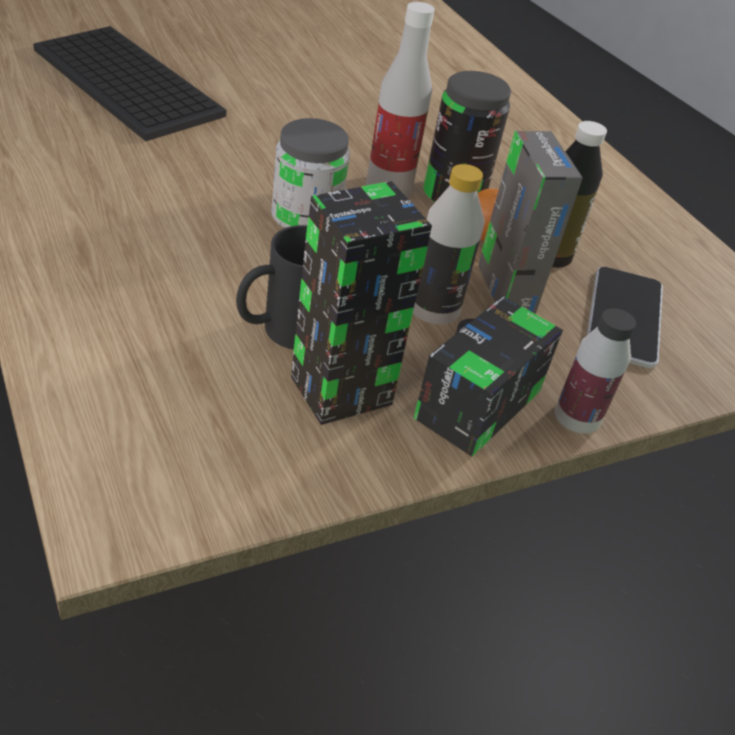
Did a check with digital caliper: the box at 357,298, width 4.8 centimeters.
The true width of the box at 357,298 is 4.8 centimeters.
